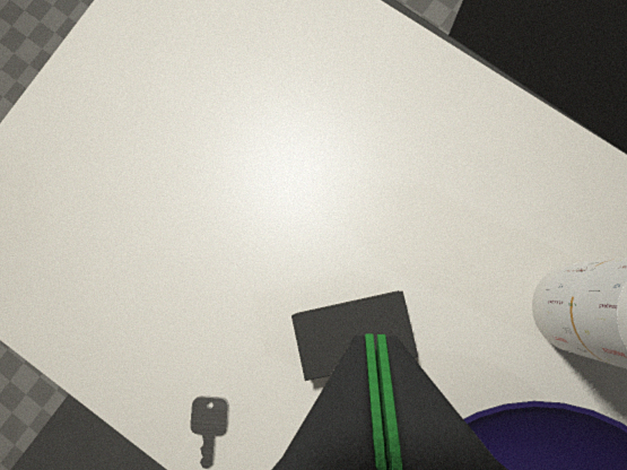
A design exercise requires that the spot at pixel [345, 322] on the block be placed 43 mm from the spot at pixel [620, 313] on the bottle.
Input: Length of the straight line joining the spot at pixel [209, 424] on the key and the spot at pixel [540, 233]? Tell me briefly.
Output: Around 240 mm, point to point.
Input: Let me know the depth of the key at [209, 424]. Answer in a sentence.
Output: I'd say 273 mm.
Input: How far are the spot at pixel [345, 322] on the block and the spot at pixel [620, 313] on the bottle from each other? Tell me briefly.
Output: About 133 mm, straight-line.
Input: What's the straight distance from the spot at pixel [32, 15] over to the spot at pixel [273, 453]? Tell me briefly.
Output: Just about 1221 mm.
